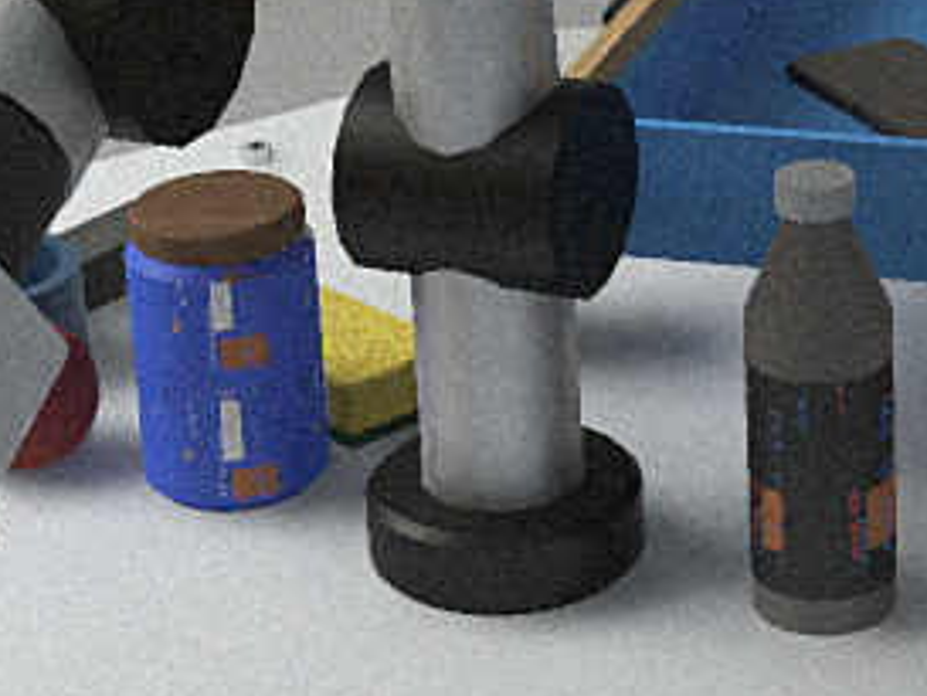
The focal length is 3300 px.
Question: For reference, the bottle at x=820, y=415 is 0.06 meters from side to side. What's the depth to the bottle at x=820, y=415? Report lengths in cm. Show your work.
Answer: Actual span = 6.0 cm (from the question)
Opposite edges: (749, 399), (891, 395)
Span in the image = √((891 - 749)² + (399 - 395)²) = 142 px
Distance from the camera = focal length × actual span / span in the image = 3300 × 6.0 / 142 = 139.4 cm
